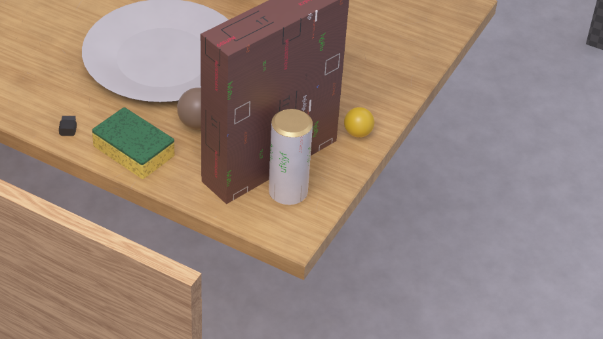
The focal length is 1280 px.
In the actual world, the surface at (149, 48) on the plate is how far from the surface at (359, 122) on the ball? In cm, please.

36 cm

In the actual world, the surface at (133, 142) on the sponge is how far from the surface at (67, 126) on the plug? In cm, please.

11 cm

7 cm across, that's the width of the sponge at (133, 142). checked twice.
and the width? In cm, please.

7 cm

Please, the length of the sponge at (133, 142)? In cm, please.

10 cm

